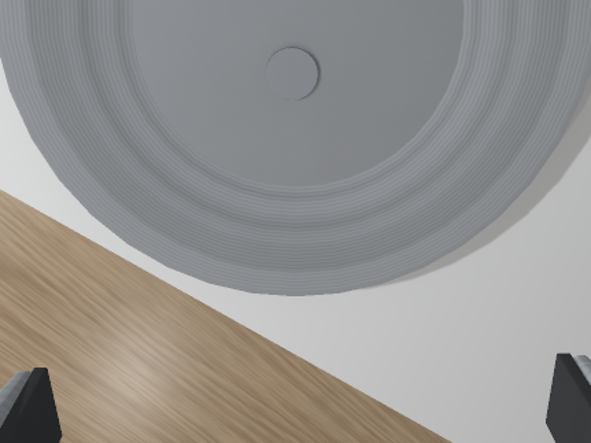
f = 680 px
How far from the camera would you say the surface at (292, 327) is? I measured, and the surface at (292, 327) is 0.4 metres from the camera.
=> 0.4 metres.
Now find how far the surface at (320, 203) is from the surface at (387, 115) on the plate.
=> 0.057 metres.
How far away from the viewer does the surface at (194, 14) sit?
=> 0.316 metres.
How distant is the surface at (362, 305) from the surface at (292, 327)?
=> 0.043 metres.
